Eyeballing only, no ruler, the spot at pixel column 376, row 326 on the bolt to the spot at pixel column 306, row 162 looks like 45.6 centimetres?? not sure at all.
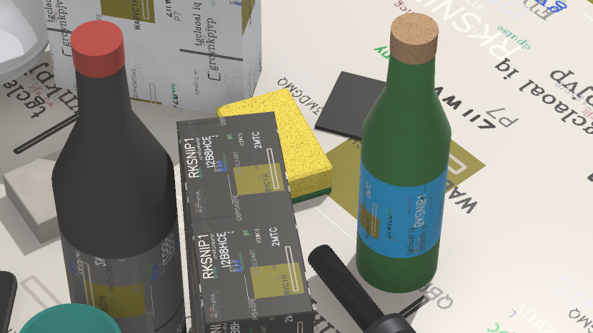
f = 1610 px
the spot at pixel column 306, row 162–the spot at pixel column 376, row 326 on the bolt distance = 16.6 centimetres
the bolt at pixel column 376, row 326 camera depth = 110.2 centimetres
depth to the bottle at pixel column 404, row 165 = 106.8 centimetres
